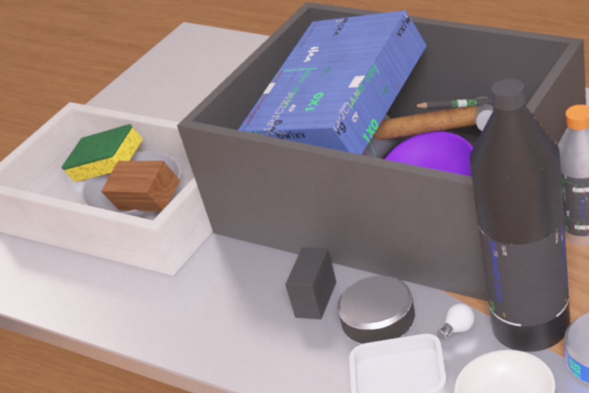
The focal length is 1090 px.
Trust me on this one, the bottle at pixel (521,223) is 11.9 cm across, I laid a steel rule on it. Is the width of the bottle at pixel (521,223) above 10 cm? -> yes
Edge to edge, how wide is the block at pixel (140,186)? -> approximately 8.8 cm
